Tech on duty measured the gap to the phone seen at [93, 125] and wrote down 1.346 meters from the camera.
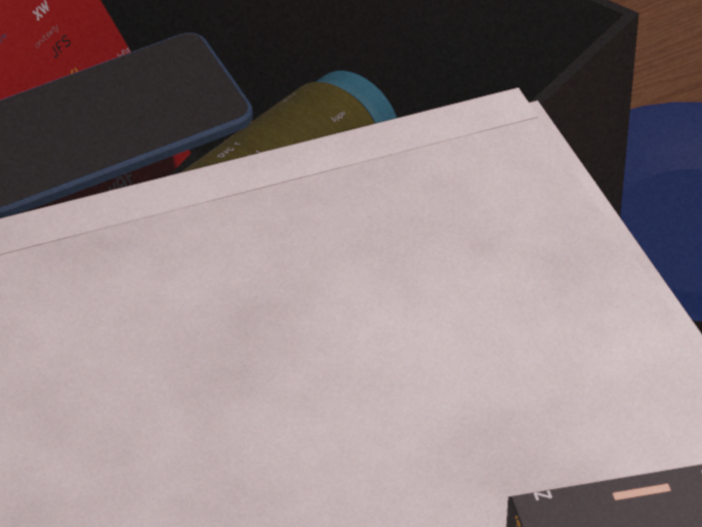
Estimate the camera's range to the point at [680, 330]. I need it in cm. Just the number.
84.4

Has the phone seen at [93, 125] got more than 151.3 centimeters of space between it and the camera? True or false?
false

